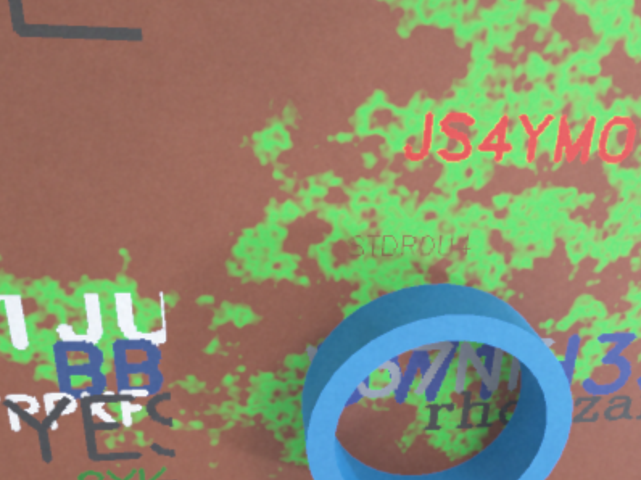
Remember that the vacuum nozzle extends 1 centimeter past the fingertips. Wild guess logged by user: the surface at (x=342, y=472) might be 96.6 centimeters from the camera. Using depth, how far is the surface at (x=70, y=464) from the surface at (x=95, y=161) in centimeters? 11.5 centimeters.
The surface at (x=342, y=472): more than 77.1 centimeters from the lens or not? No.
